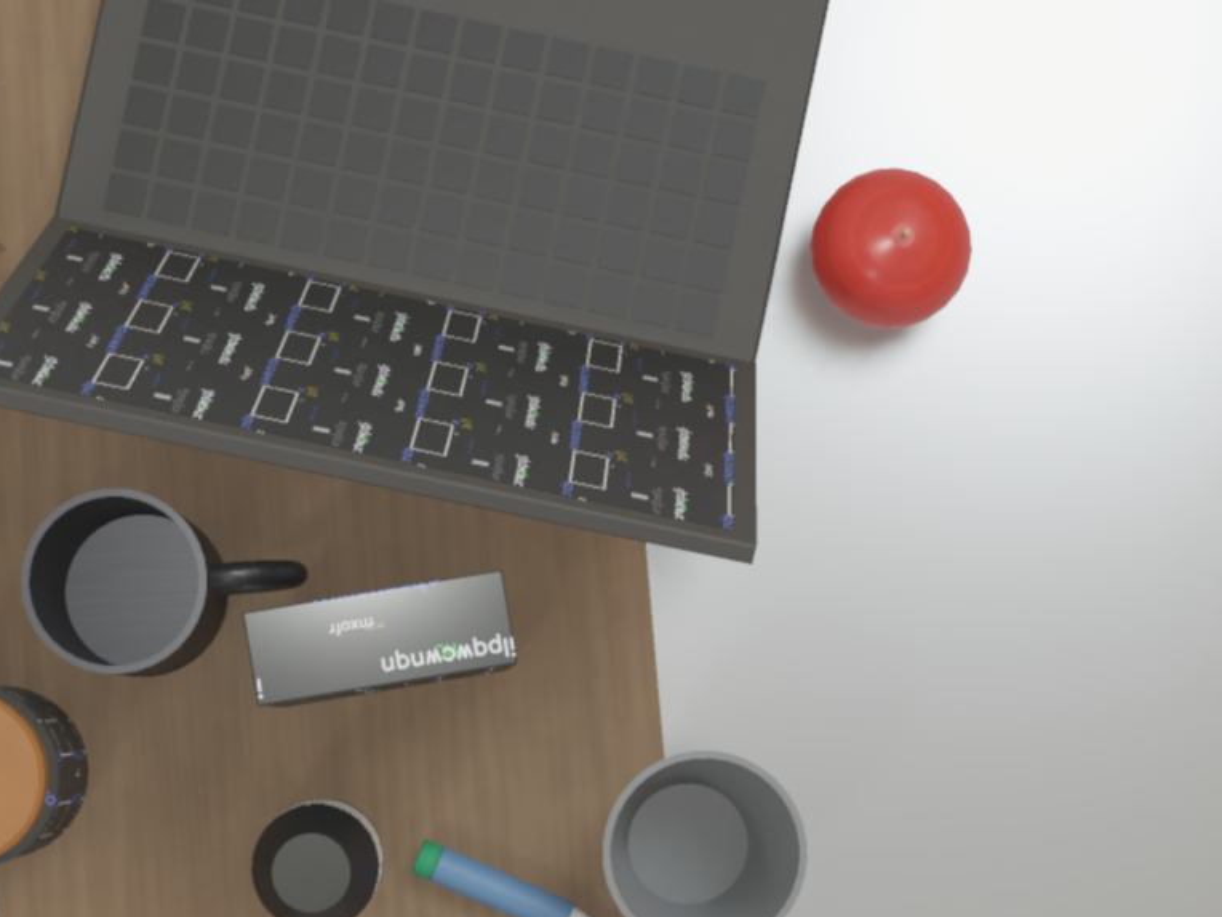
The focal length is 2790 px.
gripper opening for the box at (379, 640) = 4 cm
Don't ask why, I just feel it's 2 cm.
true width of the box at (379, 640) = 4 cm
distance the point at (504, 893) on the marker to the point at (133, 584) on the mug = 20 cm
